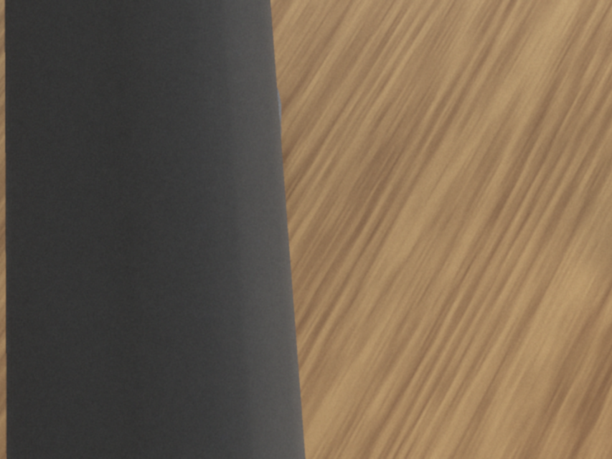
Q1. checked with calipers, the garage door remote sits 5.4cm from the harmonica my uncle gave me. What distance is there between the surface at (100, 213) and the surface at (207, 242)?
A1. 2.1cm

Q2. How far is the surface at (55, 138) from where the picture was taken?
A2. 35.9cm

